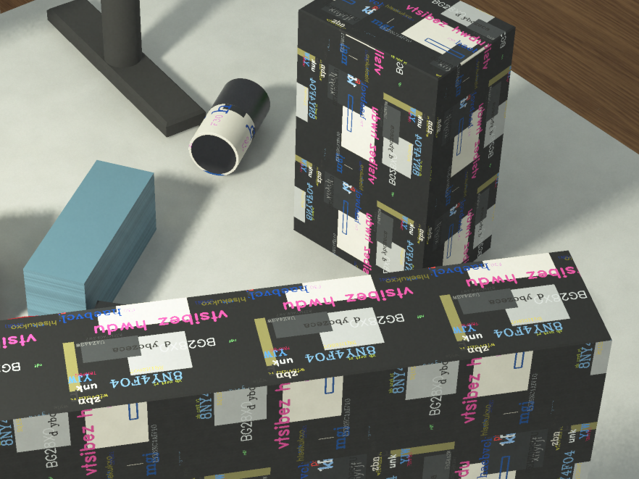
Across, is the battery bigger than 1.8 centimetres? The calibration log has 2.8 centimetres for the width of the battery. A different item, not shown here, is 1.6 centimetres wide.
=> Yes
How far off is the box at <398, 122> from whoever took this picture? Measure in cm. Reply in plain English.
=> Depth: 83.6 centimetres.
